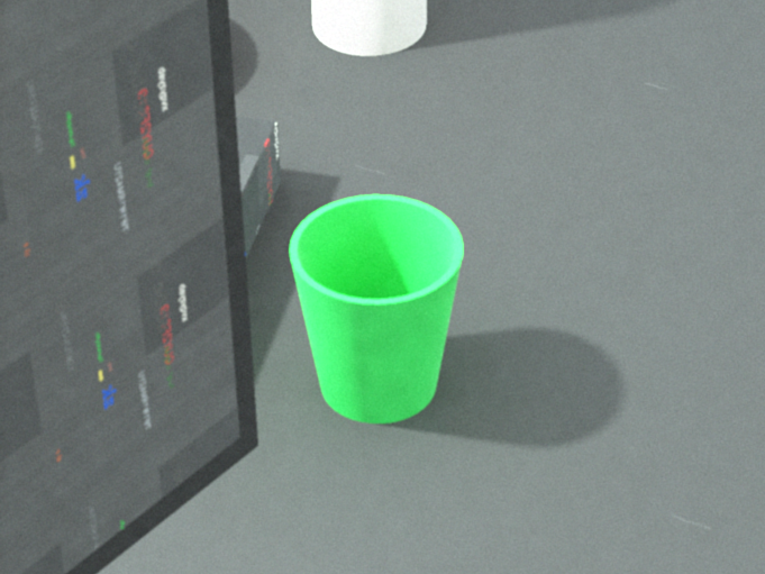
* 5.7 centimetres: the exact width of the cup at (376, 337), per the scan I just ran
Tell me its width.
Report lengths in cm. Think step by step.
Physical span ~ 5.7 cm (given)
So the width is 5.7 cm.
